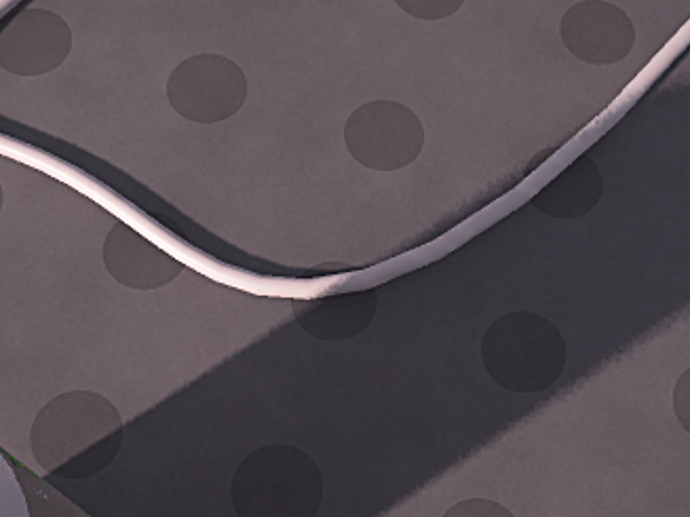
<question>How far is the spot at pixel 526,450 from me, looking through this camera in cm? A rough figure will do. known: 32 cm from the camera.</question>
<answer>32 cm.</answer>
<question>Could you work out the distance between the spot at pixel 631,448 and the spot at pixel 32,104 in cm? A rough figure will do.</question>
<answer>About 23 cm.</answer>
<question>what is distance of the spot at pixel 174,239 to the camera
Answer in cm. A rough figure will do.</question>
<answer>About 34 cm.</answer>
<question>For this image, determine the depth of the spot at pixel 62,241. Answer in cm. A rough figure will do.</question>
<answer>About 34 cm.</answer>
